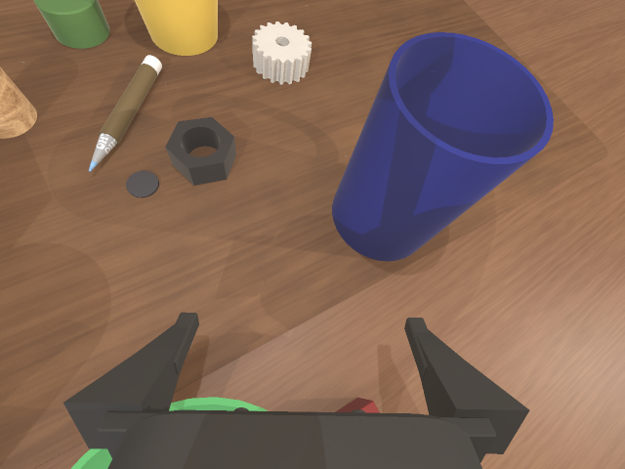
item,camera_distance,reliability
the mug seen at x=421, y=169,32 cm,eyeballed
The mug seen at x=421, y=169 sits 13.4 cm from the camera.
